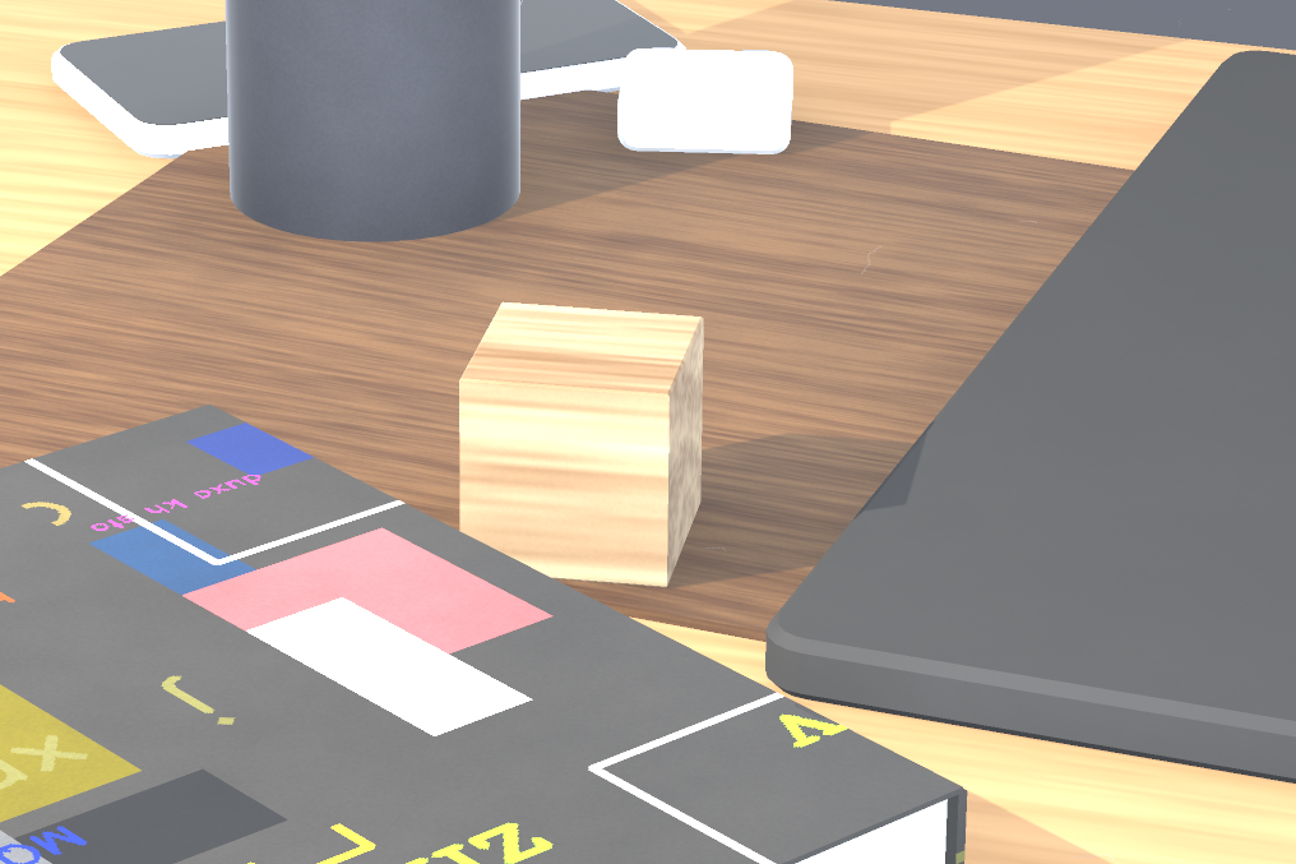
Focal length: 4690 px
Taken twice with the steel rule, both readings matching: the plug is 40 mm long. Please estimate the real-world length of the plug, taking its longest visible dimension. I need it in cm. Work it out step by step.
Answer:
Physical size: about 4.0 cm (your figure)
There's nothing to calculate: the length is 4.0 cm.
